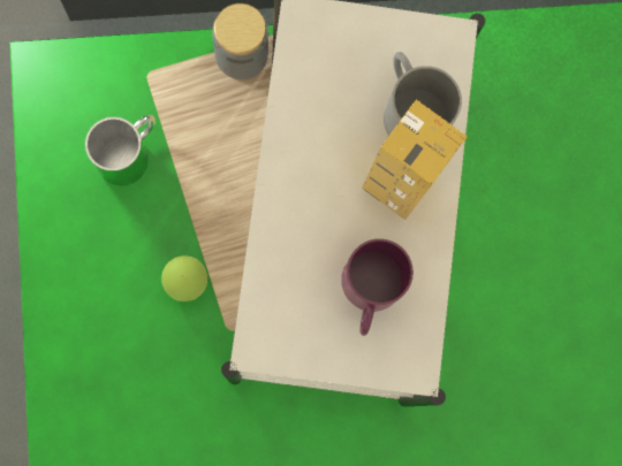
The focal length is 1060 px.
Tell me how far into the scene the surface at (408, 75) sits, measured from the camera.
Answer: 1.344 metres
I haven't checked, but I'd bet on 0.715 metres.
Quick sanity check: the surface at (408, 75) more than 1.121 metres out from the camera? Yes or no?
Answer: yes
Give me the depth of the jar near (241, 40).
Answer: 1.609 metres
